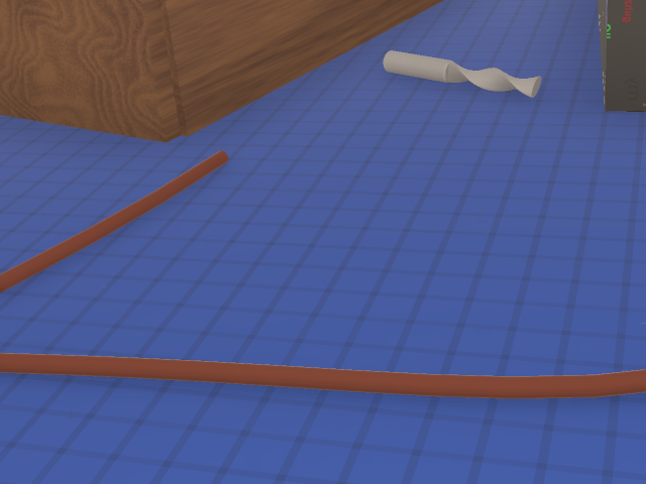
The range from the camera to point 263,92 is 452 mm.
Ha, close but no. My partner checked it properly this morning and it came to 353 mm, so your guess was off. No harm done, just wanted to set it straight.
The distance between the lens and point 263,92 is 353 mm.
